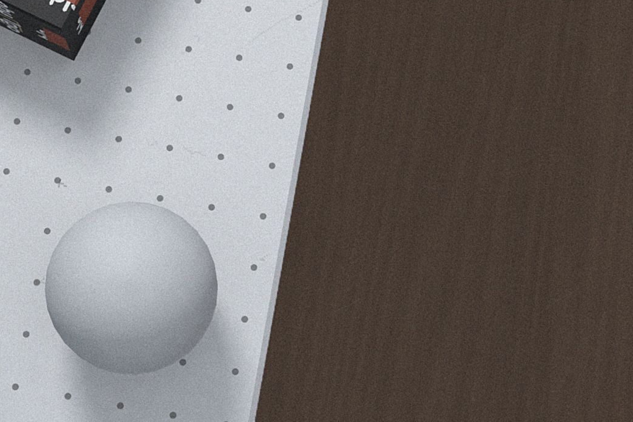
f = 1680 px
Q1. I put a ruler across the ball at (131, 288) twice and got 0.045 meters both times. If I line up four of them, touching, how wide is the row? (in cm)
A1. 18cm

